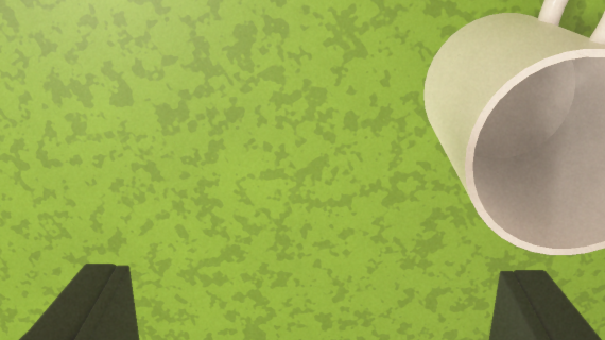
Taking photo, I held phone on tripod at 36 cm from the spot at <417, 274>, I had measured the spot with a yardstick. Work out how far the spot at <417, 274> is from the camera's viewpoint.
36 cm

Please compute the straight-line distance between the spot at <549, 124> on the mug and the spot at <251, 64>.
17 cm

